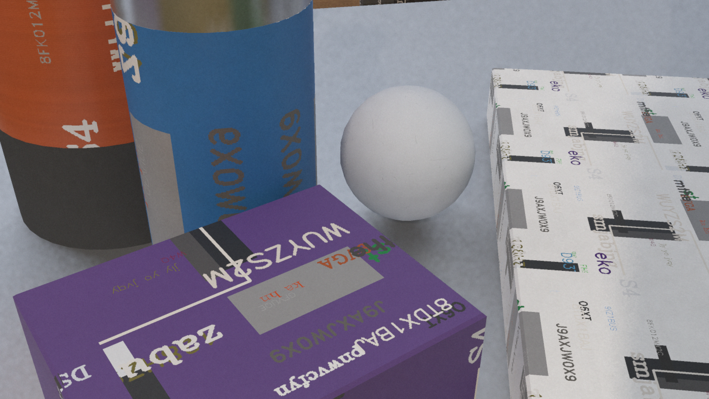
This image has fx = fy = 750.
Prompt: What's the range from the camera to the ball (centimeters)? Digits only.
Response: 24.4

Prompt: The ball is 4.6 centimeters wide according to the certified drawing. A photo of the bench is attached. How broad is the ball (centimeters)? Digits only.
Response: 4.6

